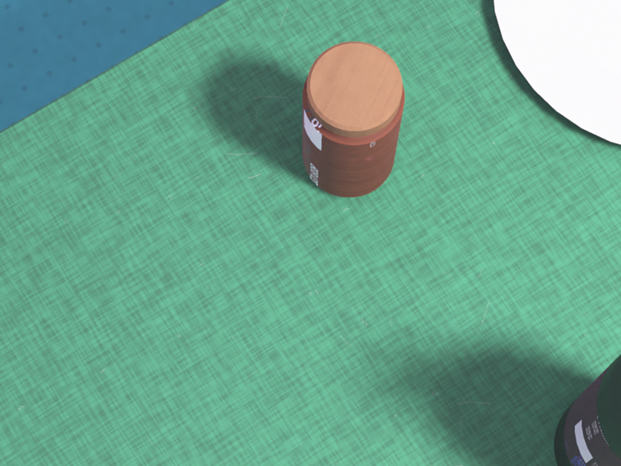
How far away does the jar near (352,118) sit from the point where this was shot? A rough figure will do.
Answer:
approximately 0.91 meters
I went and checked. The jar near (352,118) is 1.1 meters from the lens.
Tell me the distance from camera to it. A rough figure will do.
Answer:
1.1 meters
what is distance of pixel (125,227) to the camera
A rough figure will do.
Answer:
approximately 1.24 meters
